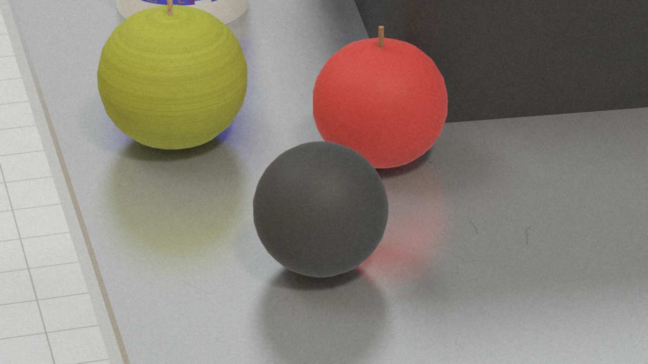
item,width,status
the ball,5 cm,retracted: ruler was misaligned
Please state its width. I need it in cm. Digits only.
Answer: 6
